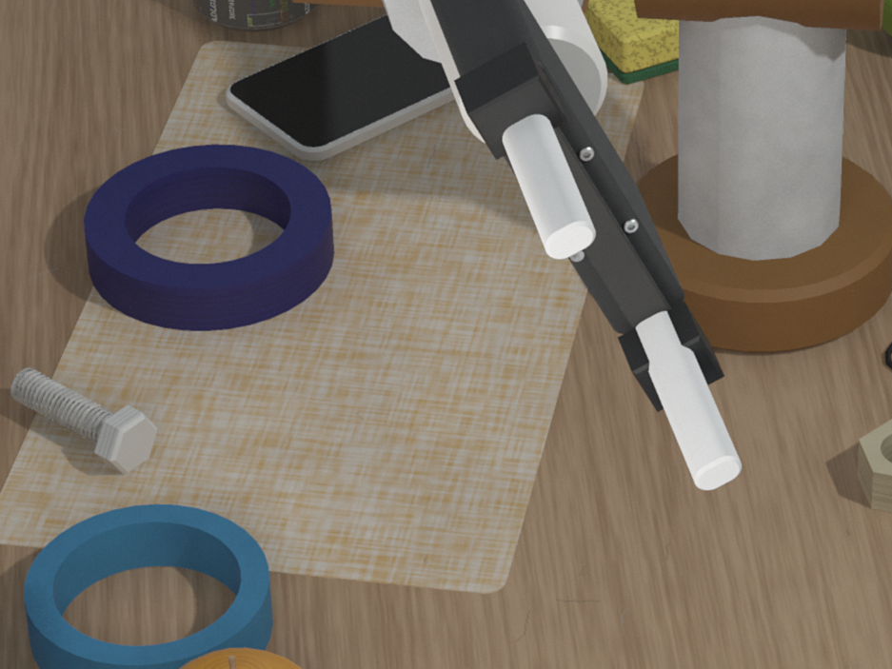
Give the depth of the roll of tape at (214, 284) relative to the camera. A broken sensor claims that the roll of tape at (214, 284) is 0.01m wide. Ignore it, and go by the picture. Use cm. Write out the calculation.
Actual span ≈ 11.1 cm
Opposite edges: (86, 248), (332, 227)
Span in the image = √((332 - 86)² + (248 - 227)²) = 247 px
Focal length ≈ 3850 px
Depth = focal length · actual span / span in the image = 3850 · 11.1 / 247 = 173.0 cm
